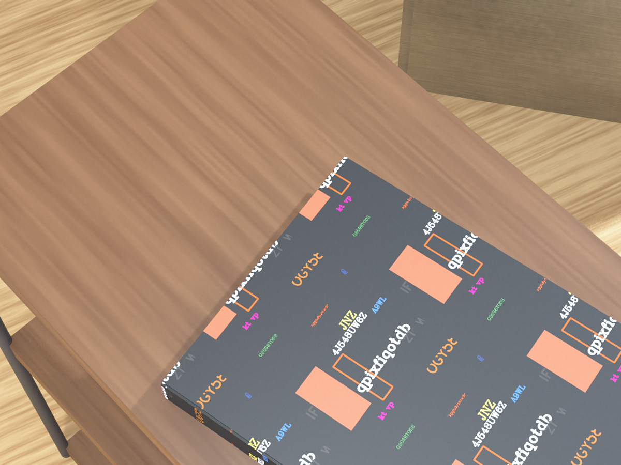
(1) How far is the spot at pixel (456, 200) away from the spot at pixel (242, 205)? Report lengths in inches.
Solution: That's roughly 3.7 inches.
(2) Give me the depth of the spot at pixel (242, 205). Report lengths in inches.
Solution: Depth: 22.9 inches.
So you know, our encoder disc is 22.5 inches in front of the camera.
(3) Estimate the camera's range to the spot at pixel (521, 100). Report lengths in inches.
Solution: About 41.6 inches from the camera.
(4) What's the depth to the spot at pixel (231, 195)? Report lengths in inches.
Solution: Around 23 inches.
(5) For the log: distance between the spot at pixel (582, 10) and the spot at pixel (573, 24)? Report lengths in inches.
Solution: ~0.7 inches
